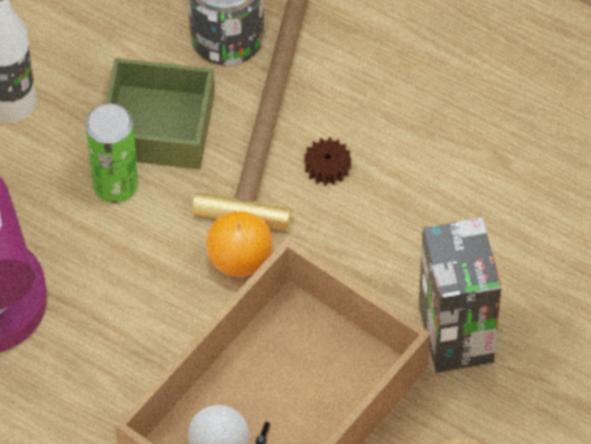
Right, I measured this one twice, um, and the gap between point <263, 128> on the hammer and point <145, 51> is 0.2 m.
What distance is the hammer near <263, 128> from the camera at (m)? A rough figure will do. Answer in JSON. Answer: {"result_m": 3.6}
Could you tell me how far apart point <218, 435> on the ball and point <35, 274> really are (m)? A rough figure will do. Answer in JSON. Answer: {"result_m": 0.3}
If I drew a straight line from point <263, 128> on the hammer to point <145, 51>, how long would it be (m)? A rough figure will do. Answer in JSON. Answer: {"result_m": 0.2}
